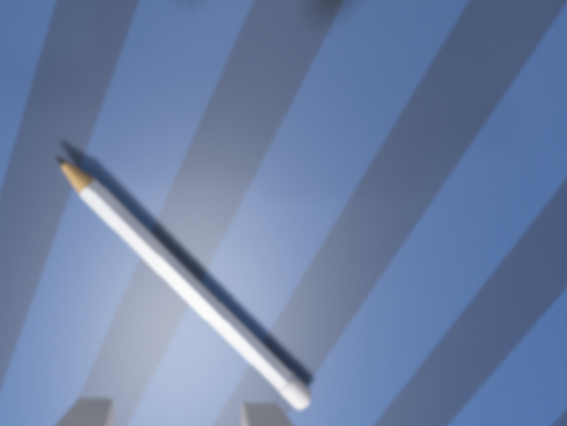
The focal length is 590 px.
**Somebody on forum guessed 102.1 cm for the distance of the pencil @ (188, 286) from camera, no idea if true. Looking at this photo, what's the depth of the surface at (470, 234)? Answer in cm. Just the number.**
18.6

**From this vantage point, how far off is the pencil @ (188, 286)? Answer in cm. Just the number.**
18.6

